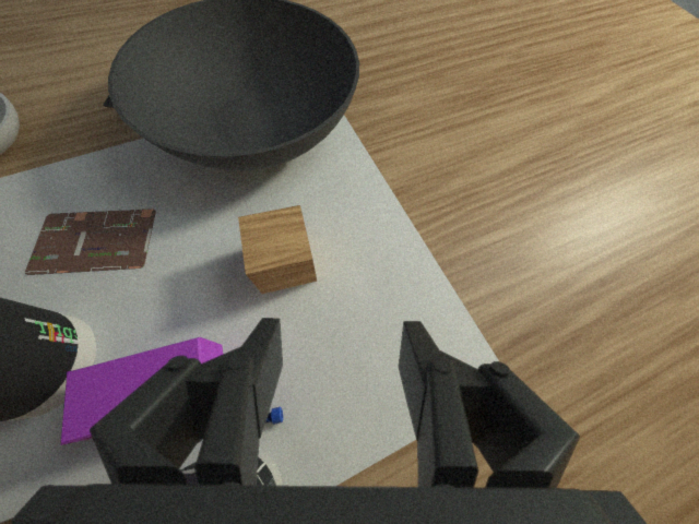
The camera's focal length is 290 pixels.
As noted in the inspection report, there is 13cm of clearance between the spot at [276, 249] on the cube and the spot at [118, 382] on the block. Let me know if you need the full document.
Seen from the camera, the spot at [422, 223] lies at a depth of 28.8cm.
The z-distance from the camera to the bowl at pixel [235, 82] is 34.6cm.
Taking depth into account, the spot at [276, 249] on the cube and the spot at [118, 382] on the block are 13cm apart.
